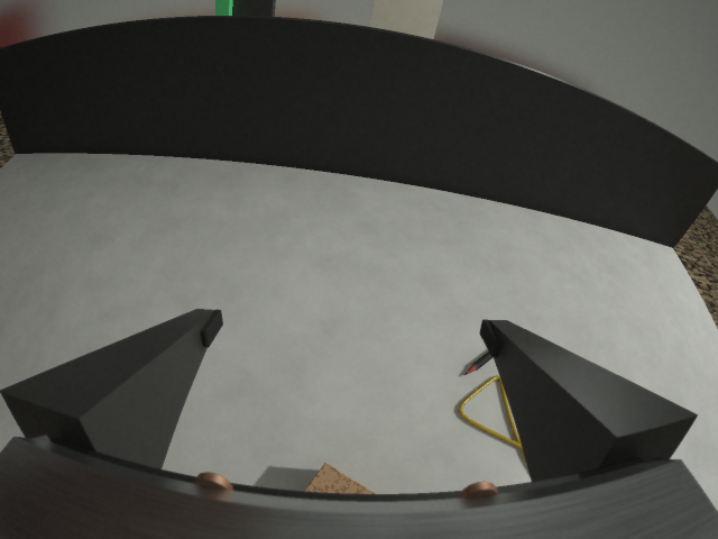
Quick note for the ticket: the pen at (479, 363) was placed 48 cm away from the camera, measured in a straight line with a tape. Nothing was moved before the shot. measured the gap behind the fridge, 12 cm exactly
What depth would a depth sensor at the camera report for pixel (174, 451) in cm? 34.7 cm
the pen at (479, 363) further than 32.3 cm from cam yes
